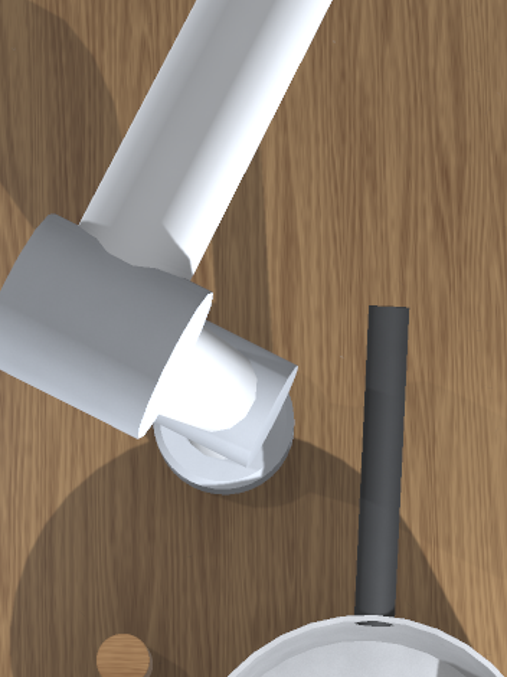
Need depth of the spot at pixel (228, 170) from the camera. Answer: That's 1.25 m.
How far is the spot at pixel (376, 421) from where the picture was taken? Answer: About 1.78 m.
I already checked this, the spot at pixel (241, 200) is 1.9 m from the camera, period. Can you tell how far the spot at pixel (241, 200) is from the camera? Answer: The answer is 1.9 m.
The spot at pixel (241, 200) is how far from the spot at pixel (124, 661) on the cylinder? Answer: 0.27 m
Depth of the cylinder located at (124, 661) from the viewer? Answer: The depth is 1.82 m.
